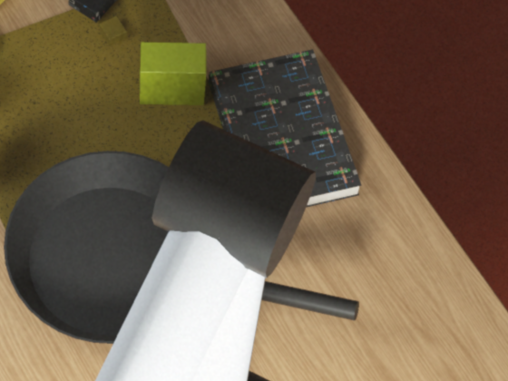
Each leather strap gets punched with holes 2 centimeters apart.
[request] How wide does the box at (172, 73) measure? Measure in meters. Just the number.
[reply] 0.08
